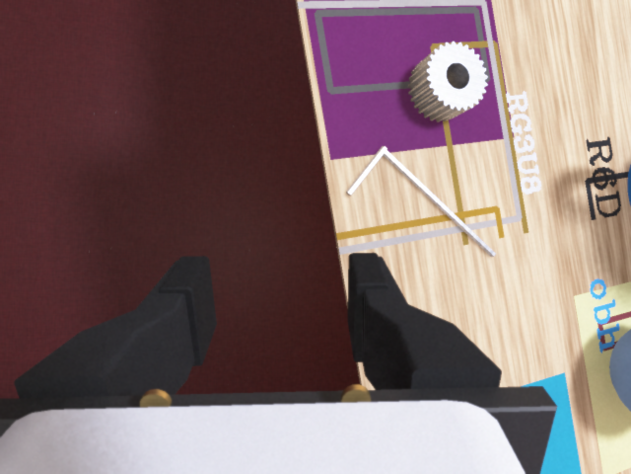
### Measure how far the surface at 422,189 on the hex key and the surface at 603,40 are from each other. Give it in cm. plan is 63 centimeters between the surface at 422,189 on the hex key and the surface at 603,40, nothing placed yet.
approx. 14.7cm

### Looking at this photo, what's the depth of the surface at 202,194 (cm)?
approx. 82.6cm

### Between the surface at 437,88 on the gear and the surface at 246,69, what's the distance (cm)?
approx. 74.5cm

